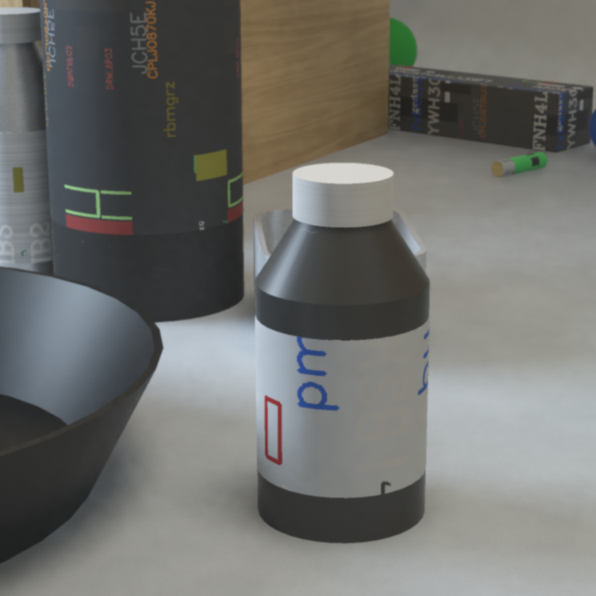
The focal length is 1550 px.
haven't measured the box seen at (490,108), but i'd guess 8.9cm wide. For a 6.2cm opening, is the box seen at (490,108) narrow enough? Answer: yep
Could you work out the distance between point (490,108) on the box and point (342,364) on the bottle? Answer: 65.9cm
